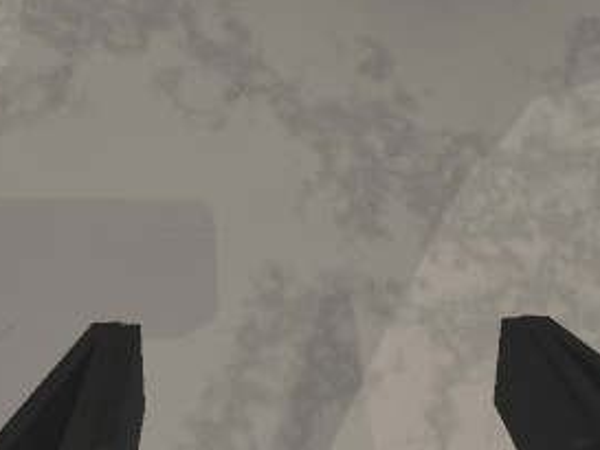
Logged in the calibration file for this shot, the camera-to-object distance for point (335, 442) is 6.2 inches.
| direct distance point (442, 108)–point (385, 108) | 0.5 inches. |
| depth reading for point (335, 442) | 6.2 inches. |
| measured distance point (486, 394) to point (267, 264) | 1.9 inches. |
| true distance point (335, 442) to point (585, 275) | 2.4 inches. |
